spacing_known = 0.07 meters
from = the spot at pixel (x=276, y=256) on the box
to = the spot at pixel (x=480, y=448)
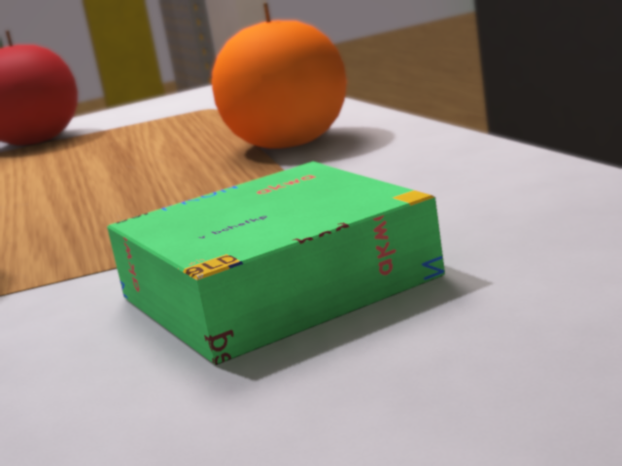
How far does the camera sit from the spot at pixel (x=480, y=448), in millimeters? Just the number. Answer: 174
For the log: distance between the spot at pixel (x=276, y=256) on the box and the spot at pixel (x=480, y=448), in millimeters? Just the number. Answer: 70
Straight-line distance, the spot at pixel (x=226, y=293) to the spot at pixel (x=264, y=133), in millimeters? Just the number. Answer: 171
